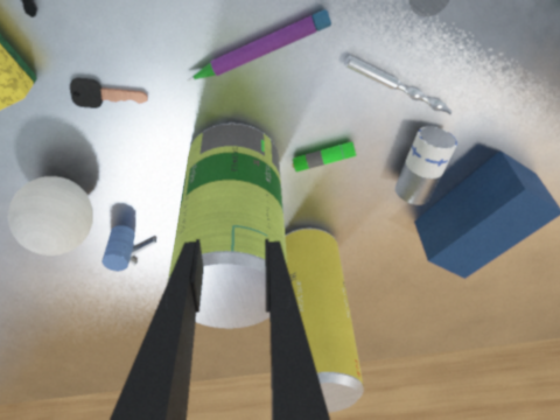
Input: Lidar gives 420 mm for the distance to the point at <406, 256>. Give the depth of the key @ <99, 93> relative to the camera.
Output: Depth: 291 mm.
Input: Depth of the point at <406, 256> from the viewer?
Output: The depth is 420 mm.
